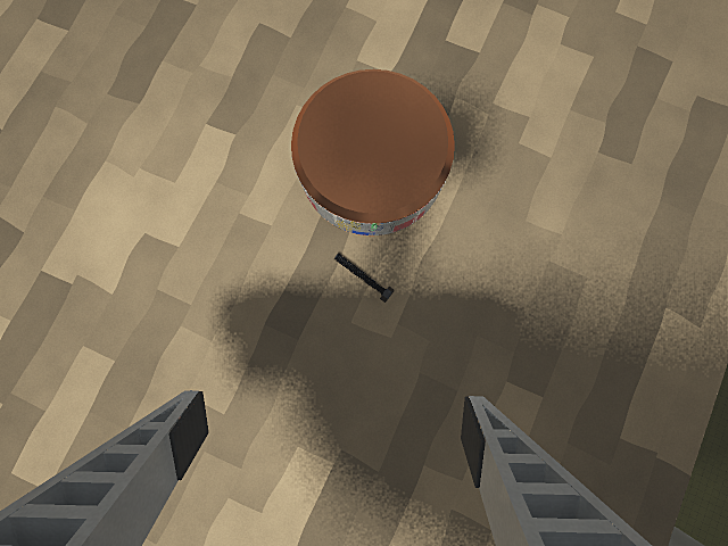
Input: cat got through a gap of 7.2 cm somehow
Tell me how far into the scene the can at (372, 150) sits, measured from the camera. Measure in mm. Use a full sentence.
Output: The z-distance from the camera to the can at (372, 150) is 197 mm.
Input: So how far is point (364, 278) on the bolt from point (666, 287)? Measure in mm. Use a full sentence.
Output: Going straight from point (364, 278) on the bolt to point (666, 287) covers 171 mm.
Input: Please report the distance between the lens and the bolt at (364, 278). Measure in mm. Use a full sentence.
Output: Measured from the camera, the bolt at (364, 278) is 218 mm away.
